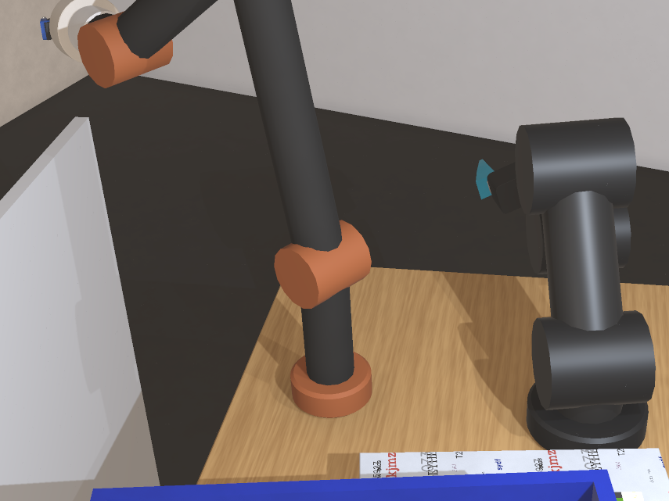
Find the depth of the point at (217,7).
3784 mm
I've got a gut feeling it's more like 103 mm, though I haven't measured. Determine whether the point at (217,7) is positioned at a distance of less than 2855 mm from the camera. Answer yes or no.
no
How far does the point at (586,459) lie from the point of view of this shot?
1089 mm
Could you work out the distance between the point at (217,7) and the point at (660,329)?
2729 mm
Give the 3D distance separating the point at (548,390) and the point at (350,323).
226 mm
